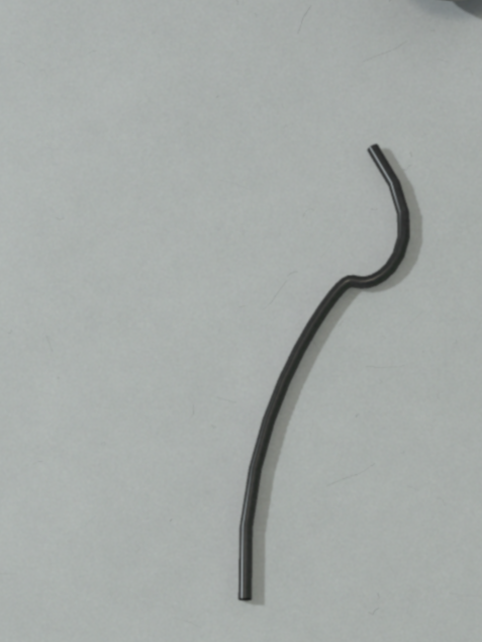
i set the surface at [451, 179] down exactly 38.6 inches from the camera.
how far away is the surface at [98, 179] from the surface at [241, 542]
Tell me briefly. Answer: The 3D distance between the surface at [241, 542] and the surface at [98, 179] comes to 7.8 inches.
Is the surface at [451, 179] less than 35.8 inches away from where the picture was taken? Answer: no
